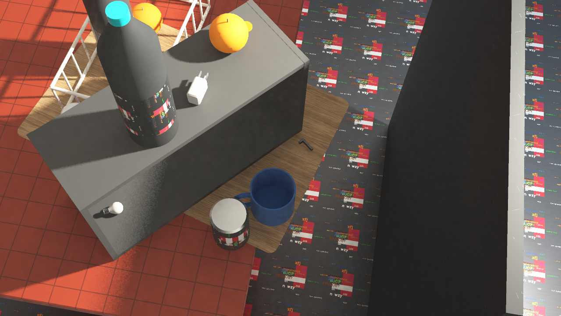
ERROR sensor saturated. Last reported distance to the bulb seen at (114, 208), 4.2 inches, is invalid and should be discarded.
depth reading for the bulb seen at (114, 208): 51.9 inches
